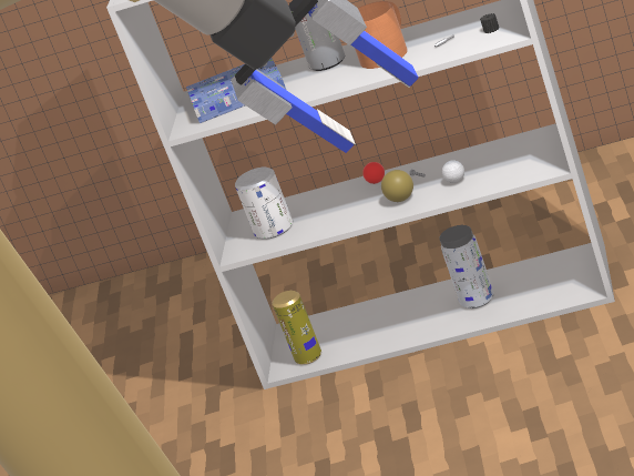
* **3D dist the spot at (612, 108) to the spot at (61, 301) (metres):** 1.25
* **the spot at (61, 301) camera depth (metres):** 3.75
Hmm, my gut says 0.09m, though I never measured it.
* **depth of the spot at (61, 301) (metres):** 3.75
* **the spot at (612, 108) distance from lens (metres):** 3.51
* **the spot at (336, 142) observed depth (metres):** 1.5
